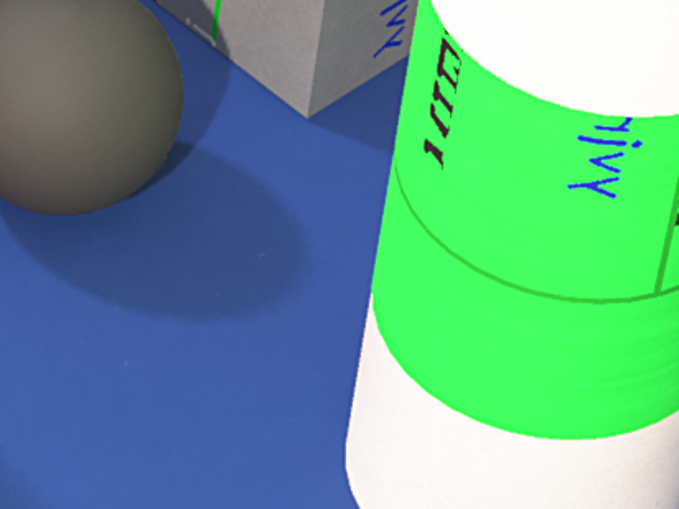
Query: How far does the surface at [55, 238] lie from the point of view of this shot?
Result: about 41.2 in
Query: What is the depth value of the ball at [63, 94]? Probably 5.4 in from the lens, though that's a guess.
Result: about 40.1 in
